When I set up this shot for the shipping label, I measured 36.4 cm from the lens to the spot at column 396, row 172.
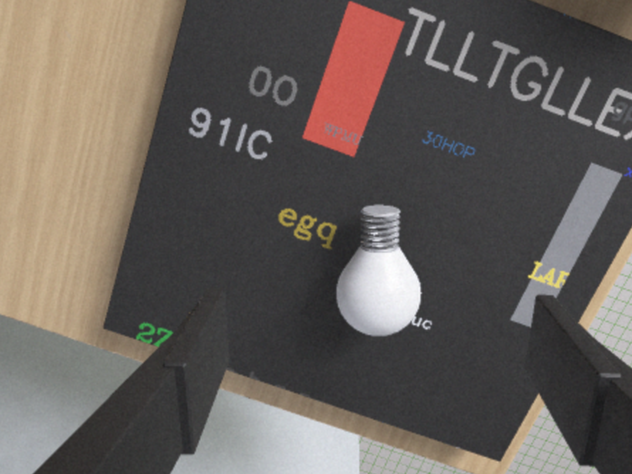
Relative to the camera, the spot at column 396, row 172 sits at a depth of 36.4 cm.
